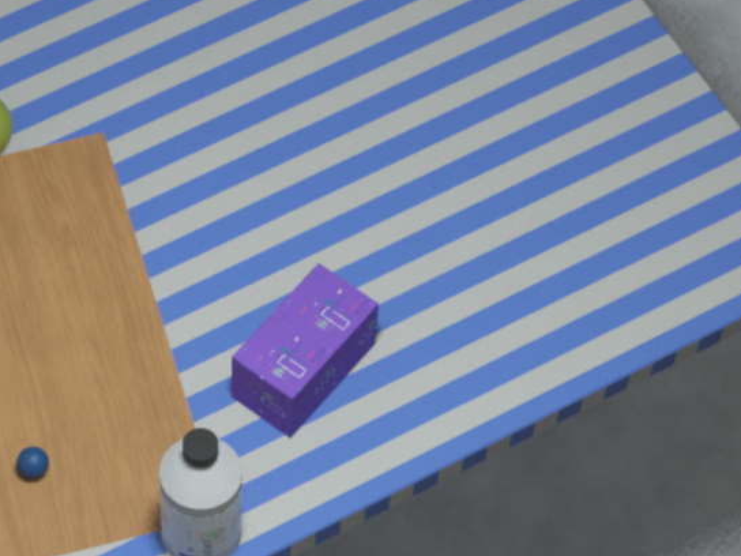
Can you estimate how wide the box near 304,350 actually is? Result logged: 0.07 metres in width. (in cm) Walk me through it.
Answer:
Actual size ≈ 7.0 cm (from the question)
So the width is 7.0 cm.
